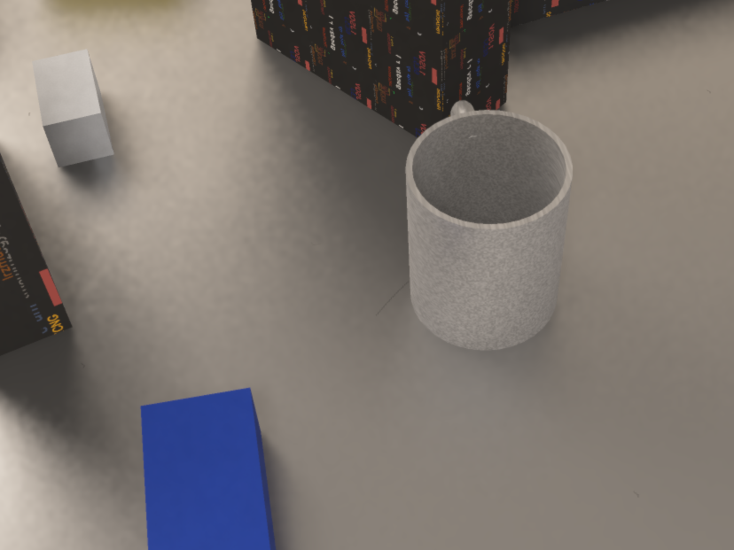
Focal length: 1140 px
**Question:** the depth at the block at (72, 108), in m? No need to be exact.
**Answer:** approximately 0.66 m

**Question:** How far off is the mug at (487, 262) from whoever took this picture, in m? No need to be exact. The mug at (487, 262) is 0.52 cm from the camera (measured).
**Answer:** 0.52 cm can't be right. It looks like about 0.52 m.

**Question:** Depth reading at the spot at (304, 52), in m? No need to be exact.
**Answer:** approximately 0.71 m

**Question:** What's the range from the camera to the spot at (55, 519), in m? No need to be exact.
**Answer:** approximately 0.53 m

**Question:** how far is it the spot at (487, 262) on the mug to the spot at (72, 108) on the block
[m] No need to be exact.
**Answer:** approximately 0.28 m

